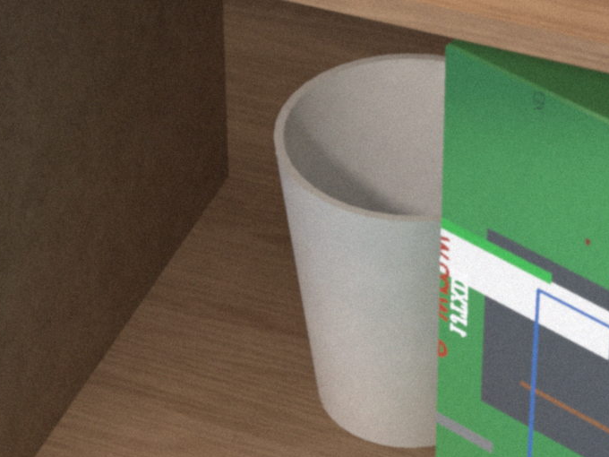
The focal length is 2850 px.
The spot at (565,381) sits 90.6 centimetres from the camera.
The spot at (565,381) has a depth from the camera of 90.6 centimetres.
